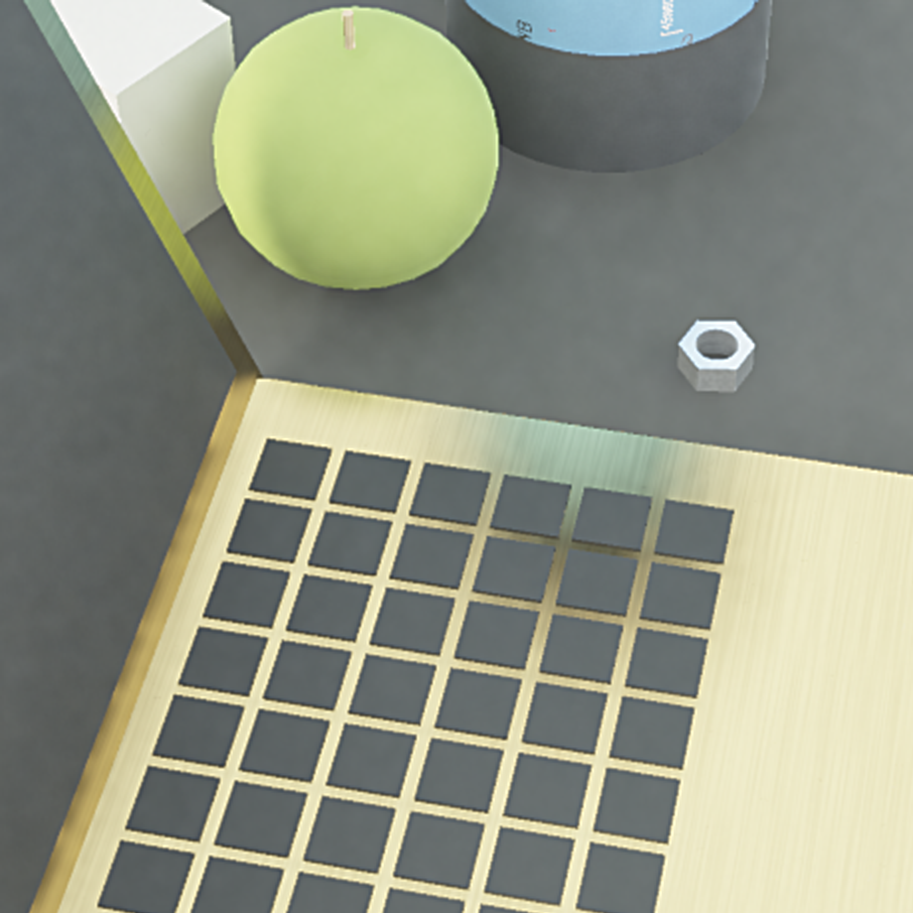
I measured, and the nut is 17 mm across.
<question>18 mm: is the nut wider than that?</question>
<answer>nope</answer>
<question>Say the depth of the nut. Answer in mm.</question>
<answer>603</answer>
